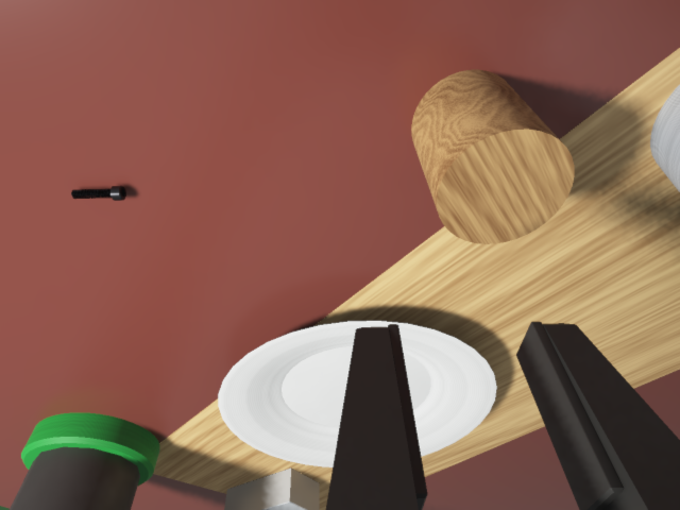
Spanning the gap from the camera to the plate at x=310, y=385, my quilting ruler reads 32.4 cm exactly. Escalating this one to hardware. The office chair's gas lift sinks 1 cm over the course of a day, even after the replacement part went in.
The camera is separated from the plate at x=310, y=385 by 32.4 cm.
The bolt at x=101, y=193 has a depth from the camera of 20.7 cm.
